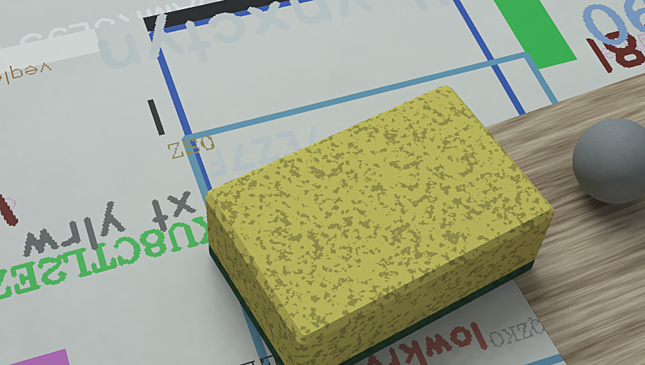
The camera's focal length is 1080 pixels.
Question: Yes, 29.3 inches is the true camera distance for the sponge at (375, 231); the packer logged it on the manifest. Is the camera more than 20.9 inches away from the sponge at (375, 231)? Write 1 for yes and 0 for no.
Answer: 1

